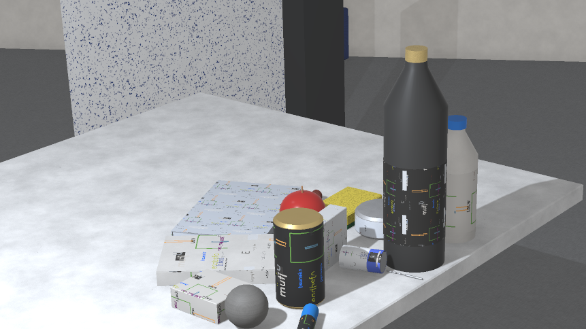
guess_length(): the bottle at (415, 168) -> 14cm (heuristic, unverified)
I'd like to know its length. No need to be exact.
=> approximately 32cm
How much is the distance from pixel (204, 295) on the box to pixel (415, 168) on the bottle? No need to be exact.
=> approximately 33cm
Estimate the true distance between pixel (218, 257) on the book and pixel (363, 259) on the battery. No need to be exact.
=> approximately 20cm
